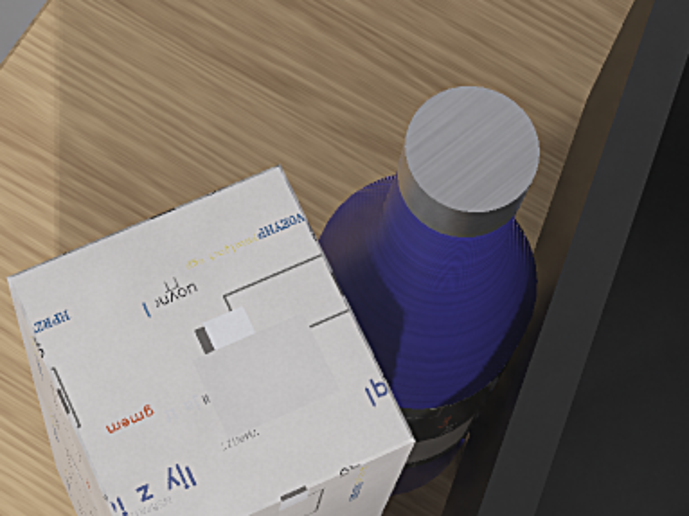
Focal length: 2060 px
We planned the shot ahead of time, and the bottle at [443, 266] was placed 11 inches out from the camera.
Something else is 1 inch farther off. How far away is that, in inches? 12
